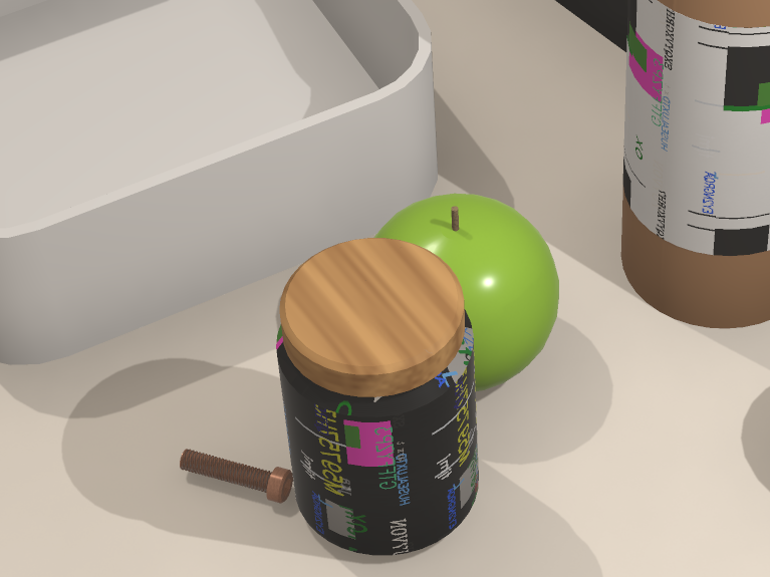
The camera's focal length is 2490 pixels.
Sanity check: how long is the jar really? Around 11.2 cm
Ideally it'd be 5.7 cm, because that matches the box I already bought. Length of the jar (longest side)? Around 11.2 cm
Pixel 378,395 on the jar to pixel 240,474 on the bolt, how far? Around 10.1 cm
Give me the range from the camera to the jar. Around 80.2 cm
